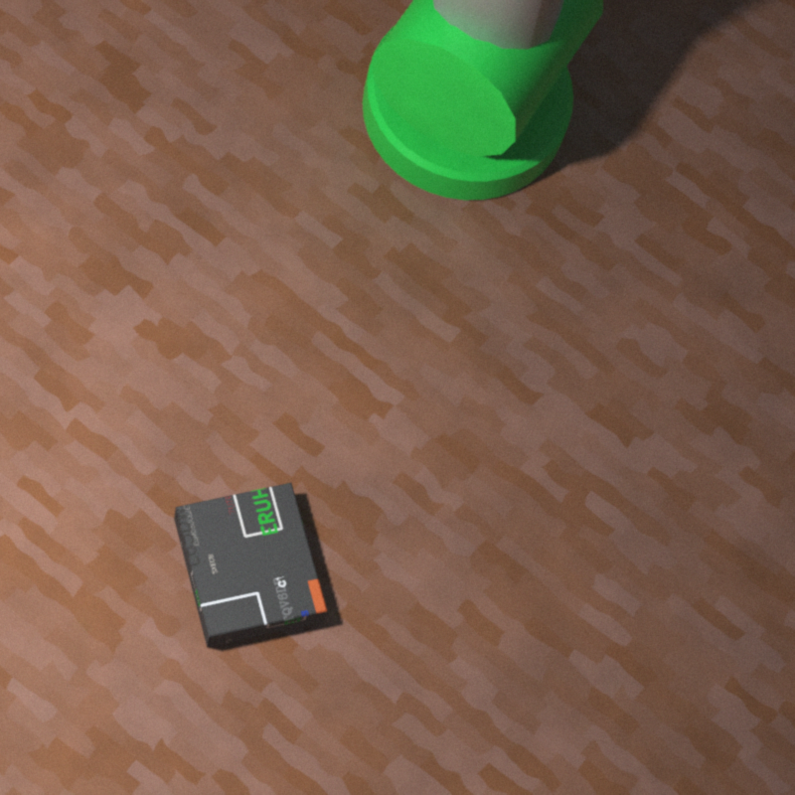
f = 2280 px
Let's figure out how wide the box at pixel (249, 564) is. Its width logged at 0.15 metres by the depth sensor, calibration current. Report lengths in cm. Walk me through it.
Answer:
Physical size = 15.0 cm (from the question)
There's nothing to calculate: the width is 15.0 cm.
